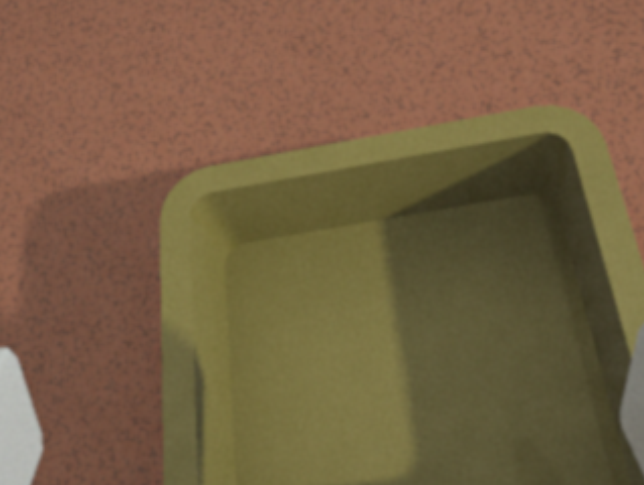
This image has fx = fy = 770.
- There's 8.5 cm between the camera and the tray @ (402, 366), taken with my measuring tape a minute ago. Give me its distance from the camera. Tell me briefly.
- It's 8.5 cm away.
